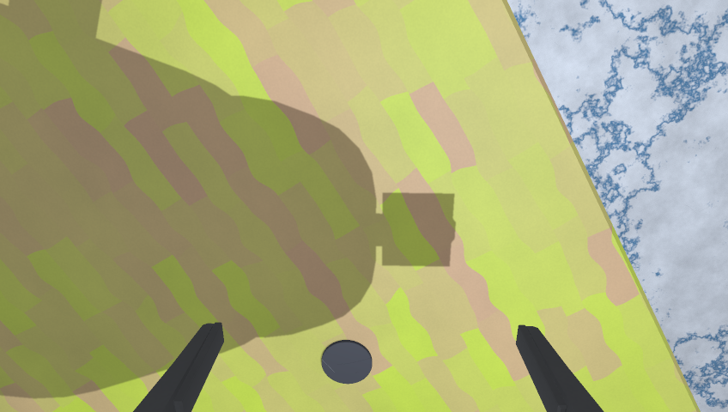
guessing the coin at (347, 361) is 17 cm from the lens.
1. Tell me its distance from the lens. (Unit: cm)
Approx. 22 cm.
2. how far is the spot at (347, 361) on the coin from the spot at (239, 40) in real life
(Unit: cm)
Approx. 15 cm.
